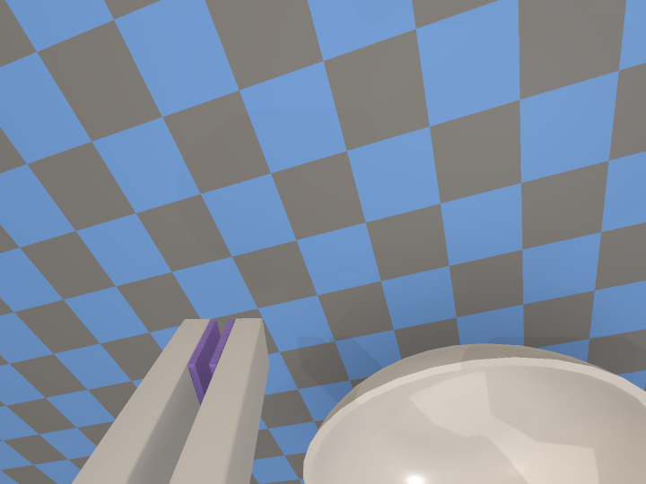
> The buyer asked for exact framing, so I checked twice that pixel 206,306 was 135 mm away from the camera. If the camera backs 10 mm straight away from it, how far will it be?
145 mm
